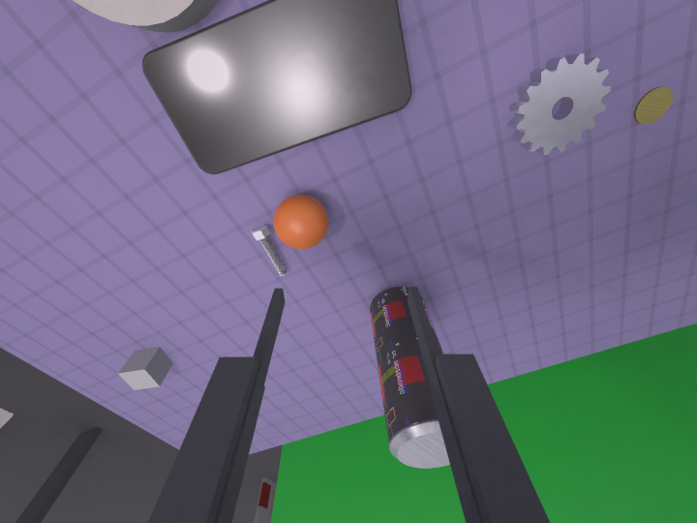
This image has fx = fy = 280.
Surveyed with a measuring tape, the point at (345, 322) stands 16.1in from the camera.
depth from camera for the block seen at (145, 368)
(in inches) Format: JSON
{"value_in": 15.4}

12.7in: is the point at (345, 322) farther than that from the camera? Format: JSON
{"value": true}

